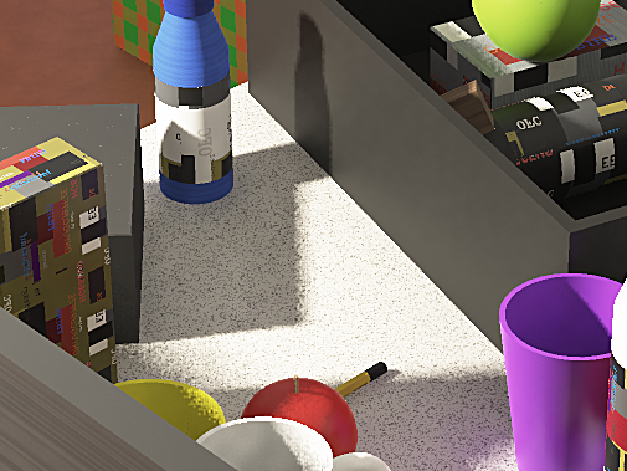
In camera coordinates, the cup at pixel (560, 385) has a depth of 1.4 metres.
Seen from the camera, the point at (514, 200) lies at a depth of 1.4 metres.
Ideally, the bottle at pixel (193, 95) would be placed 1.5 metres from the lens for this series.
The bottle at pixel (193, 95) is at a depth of 1.6 metres.
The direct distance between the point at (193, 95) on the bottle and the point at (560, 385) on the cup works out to 0.4 metres.
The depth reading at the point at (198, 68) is 1.6 metres.
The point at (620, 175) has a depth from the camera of 1.6 metres.
